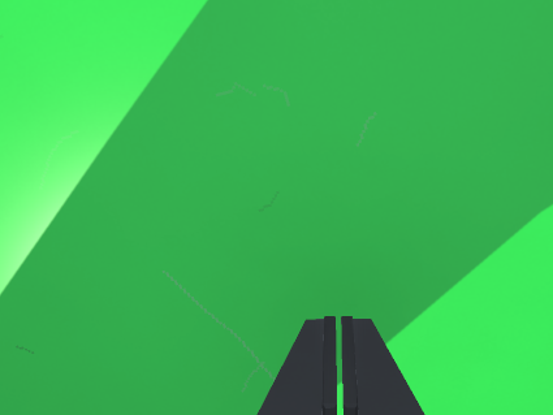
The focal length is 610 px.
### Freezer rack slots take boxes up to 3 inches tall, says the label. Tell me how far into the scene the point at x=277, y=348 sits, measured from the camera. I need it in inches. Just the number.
5.5

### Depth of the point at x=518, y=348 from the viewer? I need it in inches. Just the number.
5.2

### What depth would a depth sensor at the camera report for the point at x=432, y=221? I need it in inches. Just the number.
4.9

